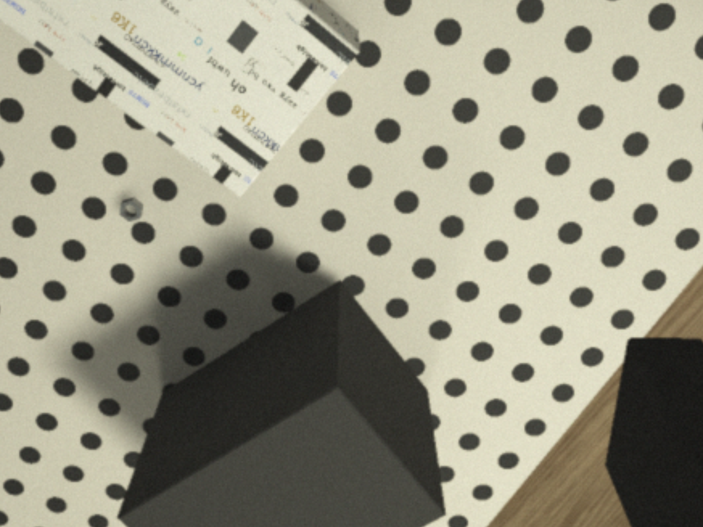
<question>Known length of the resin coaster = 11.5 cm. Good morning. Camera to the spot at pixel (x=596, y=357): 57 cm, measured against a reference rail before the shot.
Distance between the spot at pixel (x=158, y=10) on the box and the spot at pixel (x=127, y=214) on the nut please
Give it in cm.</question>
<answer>15.1</answer>
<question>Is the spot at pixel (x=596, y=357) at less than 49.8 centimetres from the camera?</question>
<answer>no</answer>
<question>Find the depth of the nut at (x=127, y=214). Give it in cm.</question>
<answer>52.2</answer>
